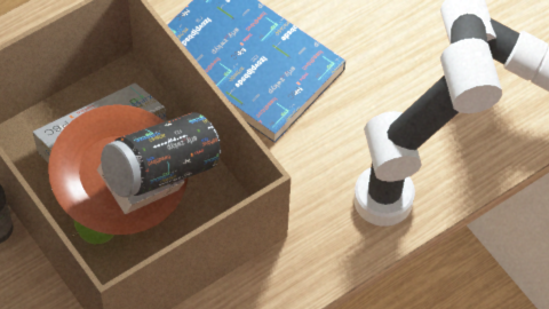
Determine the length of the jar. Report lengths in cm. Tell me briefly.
Around 16 centimeters long.
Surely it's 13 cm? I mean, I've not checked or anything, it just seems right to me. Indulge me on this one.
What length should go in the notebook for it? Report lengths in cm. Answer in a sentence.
I'd say 16 centimeters.
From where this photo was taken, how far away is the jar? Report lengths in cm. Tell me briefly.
201 centimeters.
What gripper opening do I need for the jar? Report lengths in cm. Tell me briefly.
Looks like 8 centimeters.
